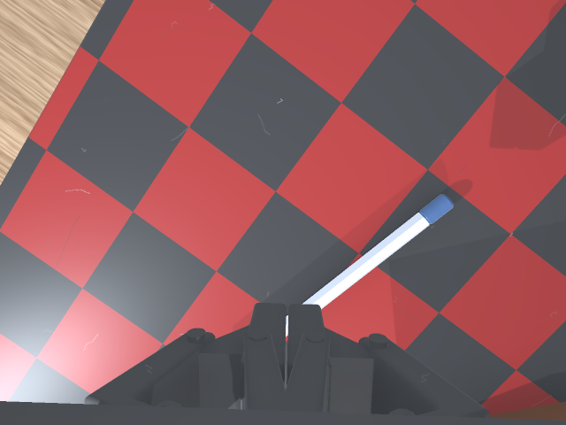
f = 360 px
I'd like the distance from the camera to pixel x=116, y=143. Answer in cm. It's about 16.6 cm away.
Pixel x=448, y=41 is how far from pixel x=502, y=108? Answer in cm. Around 3.7 cm.
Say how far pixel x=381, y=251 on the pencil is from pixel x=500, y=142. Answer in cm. Somewhere around 7 cm.
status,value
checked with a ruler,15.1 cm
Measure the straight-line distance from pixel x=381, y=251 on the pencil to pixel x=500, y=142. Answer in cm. The answer is 15.1 cm.
